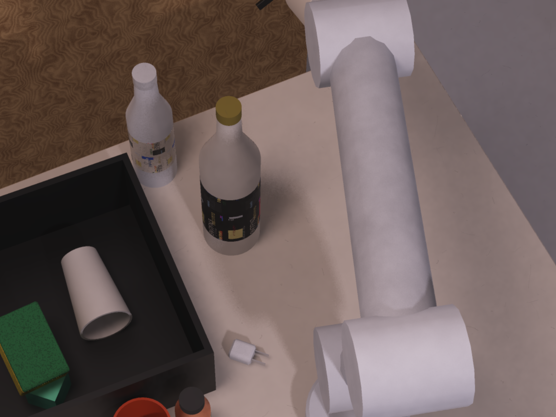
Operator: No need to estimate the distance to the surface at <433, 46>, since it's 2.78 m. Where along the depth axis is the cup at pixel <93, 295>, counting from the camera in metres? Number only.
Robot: 1.71
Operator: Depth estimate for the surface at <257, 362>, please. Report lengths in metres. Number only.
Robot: 1.73
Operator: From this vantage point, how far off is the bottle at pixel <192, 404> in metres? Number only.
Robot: 1.59
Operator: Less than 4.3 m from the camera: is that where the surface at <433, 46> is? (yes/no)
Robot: yes
